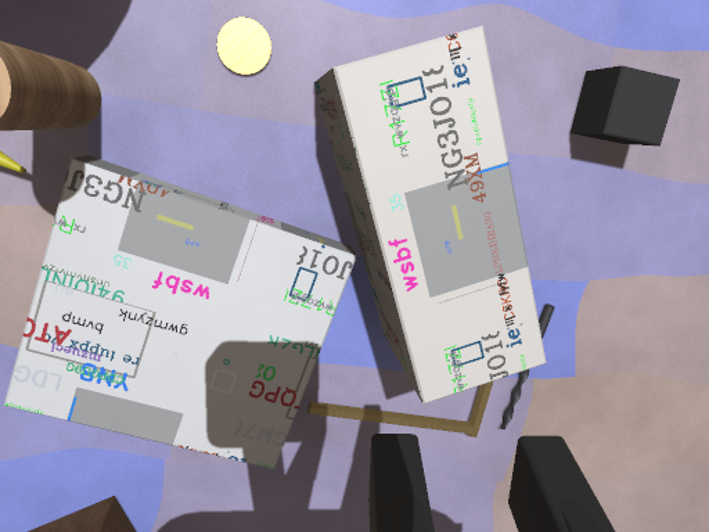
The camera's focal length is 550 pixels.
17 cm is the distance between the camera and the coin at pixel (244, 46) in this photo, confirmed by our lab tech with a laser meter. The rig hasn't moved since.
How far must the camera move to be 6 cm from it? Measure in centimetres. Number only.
11

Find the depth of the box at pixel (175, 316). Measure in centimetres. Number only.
17

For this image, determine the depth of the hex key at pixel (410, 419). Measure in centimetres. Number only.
21

